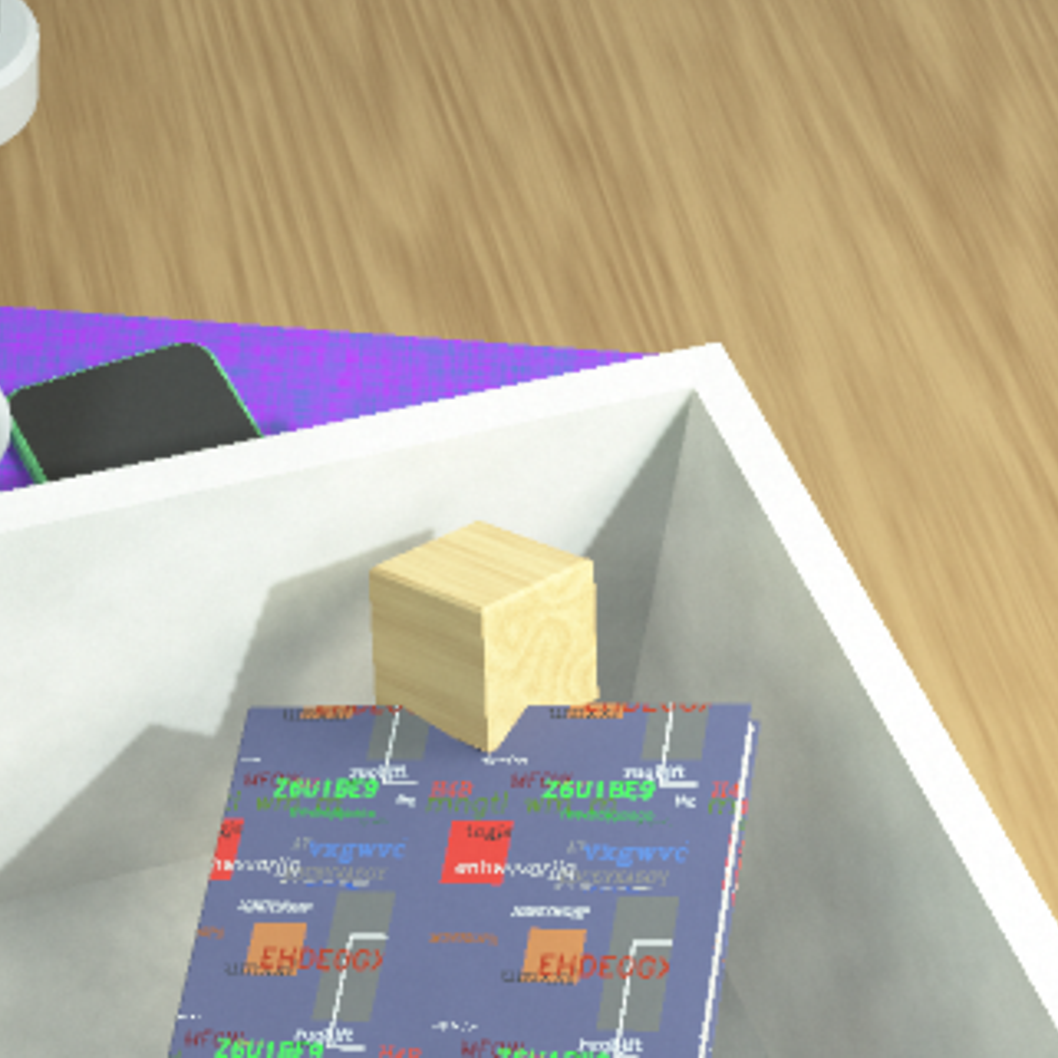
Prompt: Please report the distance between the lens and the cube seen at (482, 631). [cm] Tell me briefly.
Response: Measured from the camera, the cube seen at (482, 631) is 100.7 cm away.

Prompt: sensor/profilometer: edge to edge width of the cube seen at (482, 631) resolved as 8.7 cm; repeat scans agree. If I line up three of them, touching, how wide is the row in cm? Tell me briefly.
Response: It works out to 26.1 cm.

